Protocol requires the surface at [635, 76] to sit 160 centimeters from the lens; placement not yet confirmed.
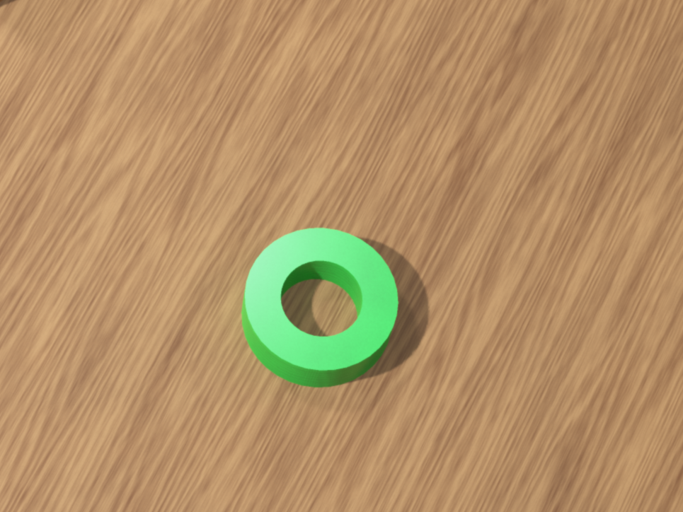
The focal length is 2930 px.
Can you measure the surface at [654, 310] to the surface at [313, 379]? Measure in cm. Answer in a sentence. The Euclidean distance from the surface at [654, 310] to the surface at [313, 379] measures 14.3 cm.
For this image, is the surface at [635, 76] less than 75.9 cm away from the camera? no
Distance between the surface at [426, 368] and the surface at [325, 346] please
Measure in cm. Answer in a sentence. In the real scene, the surface at [426, 368] and the surface at [325, 346] are separated by 4.6 cm, point to point.
